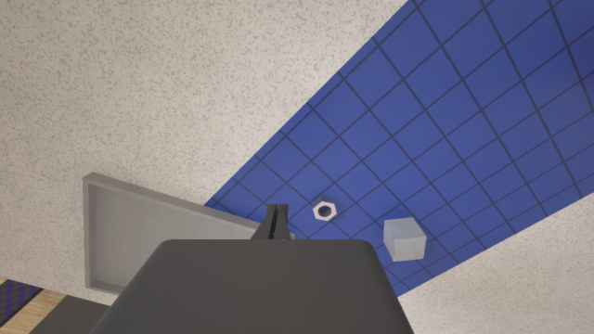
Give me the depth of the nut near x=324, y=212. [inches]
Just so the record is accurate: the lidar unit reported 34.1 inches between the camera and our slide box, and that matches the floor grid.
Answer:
approximately 10.7 inches
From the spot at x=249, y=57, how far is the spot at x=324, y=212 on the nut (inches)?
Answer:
approximately 7.4 inches
